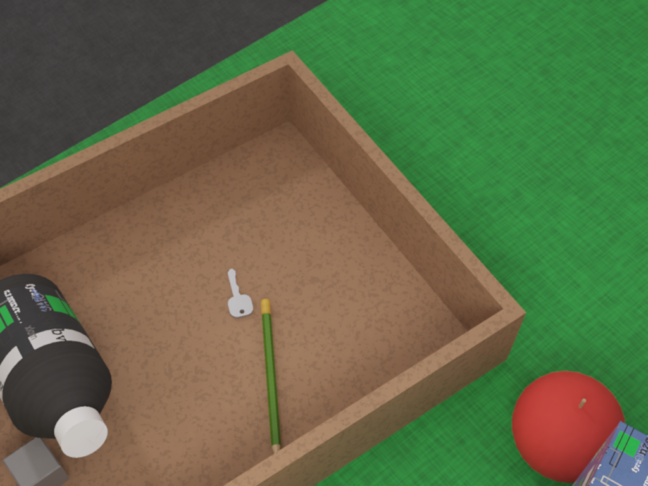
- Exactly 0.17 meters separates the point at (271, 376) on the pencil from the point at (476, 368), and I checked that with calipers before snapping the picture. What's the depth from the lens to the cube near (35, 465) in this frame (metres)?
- 0.705 meters
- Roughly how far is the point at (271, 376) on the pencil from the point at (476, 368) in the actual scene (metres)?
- 0.17 meters
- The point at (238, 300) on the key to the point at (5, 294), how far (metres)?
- 0.197 meters
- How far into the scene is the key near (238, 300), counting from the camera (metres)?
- 0.817 meters
